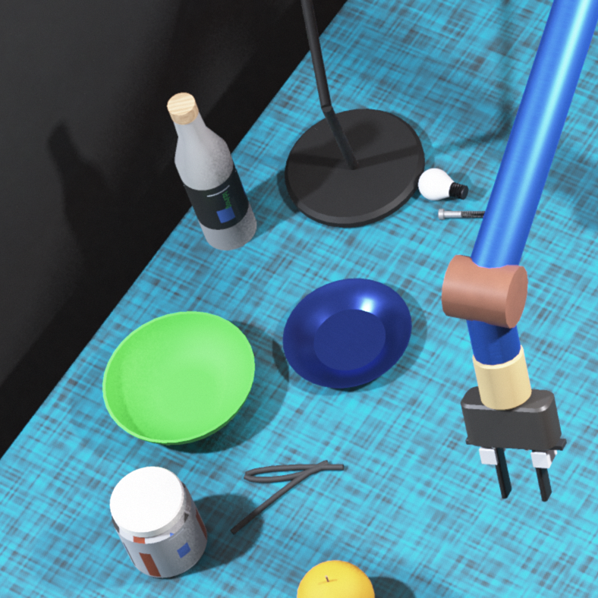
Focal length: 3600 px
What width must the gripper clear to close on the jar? roughly 0.08 m
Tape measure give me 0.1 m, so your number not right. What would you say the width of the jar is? 0.1 m
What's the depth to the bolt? roughly 4.78 m
